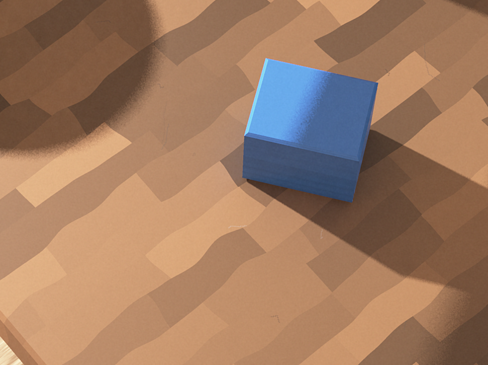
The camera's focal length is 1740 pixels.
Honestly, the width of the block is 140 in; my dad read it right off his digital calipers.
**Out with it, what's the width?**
Roughly 1.7 in. The 140 in figure must have the wrong number or unit.

